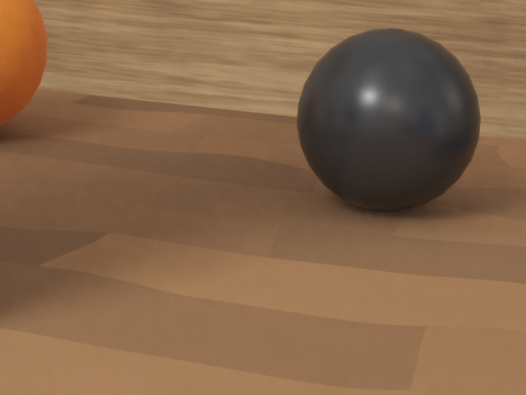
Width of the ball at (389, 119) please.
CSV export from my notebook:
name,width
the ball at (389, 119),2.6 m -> Roughly 2.6in. The 2.6 m figure must have the wrong number or unit.
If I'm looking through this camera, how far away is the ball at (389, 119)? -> 16.2in
